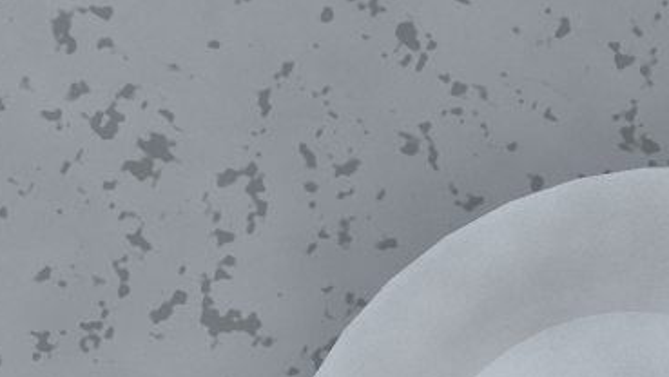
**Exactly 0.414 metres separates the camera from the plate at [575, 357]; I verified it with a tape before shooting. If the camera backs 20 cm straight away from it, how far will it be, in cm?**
61.4 cm

